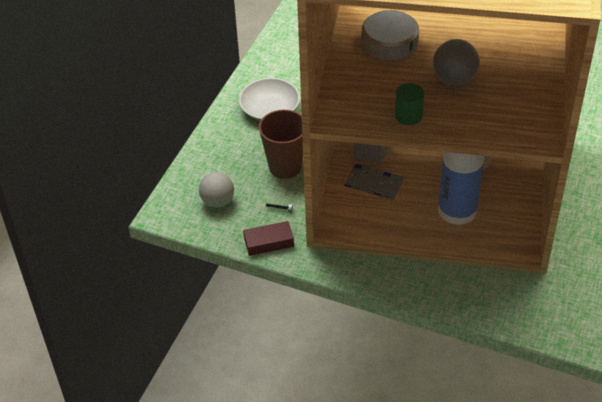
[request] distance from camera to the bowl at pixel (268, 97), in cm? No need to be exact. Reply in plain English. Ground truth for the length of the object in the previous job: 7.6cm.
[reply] It's about 198cm away.
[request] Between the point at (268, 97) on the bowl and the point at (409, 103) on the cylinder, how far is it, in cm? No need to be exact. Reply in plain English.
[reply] 49cm
